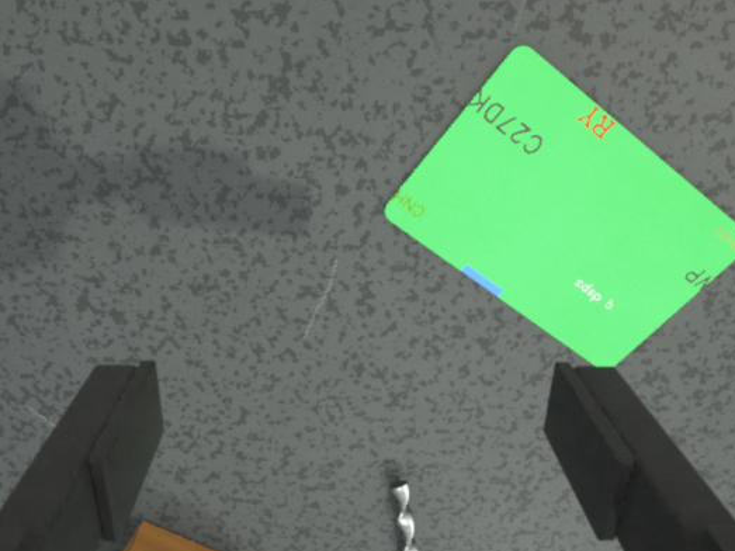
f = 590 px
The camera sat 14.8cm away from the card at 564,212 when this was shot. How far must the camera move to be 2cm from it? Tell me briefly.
That would be 12.8cm.
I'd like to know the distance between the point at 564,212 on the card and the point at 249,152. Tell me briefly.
It comes to 7.8cm.
